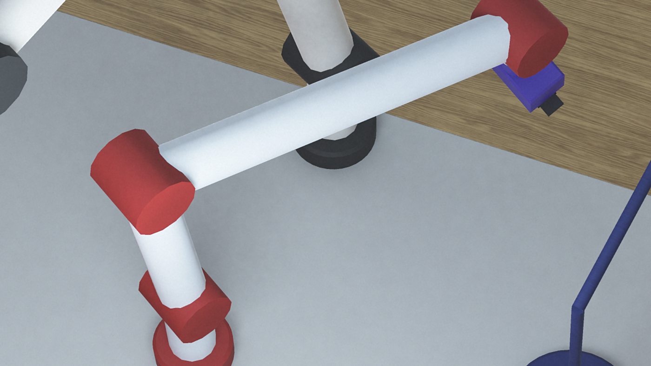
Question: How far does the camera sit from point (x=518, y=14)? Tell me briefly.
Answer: About 1.85 meters.

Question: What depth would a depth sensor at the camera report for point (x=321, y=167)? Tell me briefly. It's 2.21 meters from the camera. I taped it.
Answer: Based on your figure, 2.21 meters.

